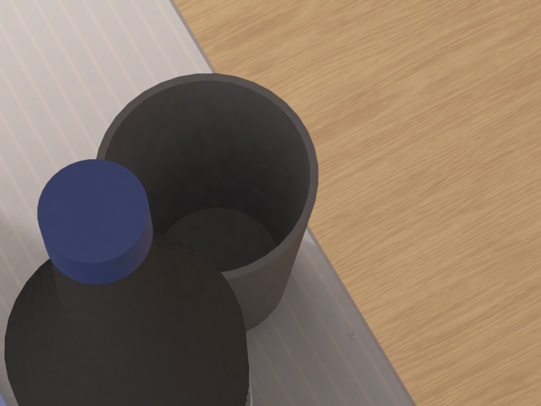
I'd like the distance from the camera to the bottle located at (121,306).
662 millimeters
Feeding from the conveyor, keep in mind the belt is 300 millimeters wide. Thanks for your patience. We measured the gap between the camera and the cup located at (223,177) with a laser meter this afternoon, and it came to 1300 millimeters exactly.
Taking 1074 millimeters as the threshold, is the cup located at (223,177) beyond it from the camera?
yes
